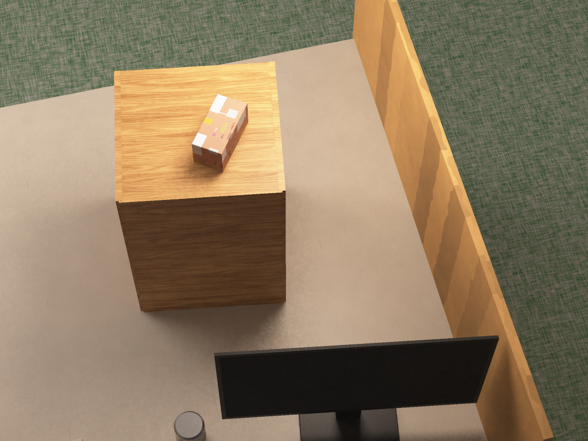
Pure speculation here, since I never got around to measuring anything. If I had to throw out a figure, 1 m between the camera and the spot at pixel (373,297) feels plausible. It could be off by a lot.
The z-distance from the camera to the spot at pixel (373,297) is 3.1 m.
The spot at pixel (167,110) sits 2.7 m from the camera.
